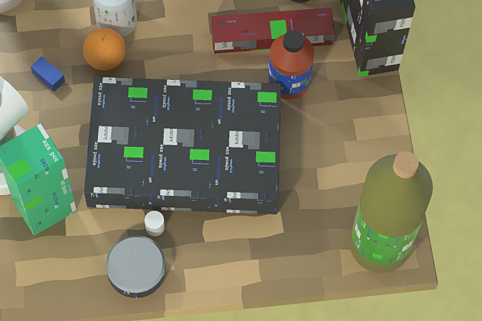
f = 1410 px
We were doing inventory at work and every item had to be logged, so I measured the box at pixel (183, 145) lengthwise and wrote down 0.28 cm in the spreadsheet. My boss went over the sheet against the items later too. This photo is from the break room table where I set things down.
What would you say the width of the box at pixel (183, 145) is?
0.19 metres.
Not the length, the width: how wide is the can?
0.08 metres.
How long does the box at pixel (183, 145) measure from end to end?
Roughly 0.28 metres. The 0.28 cm figure must have the wrong number or unit.
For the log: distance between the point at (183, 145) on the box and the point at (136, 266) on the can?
0.19 metres.
